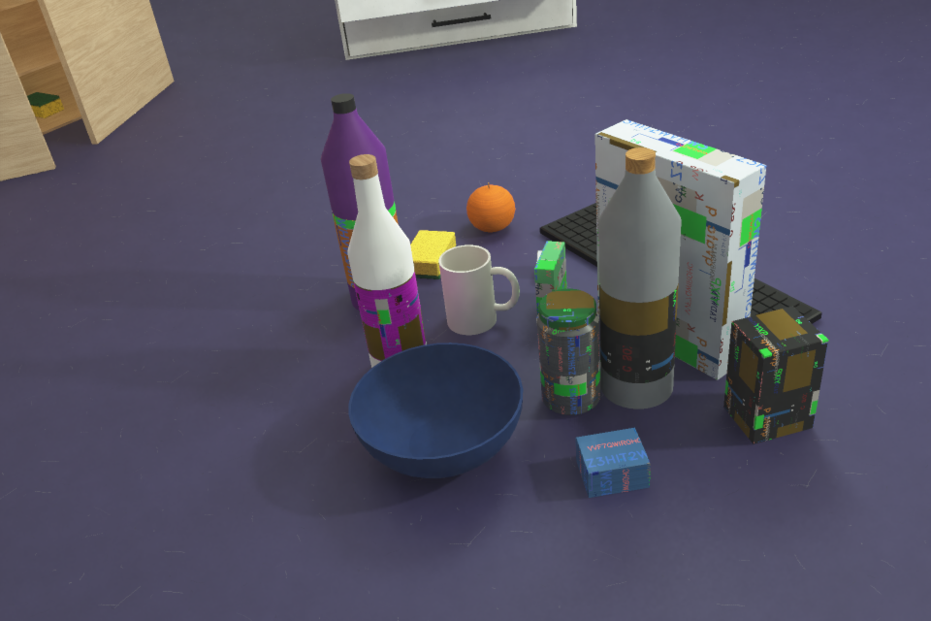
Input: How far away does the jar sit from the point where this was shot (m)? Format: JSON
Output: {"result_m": 0.957}
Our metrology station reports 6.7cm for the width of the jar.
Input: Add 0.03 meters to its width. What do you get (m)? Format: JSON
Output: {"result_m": 0.097}
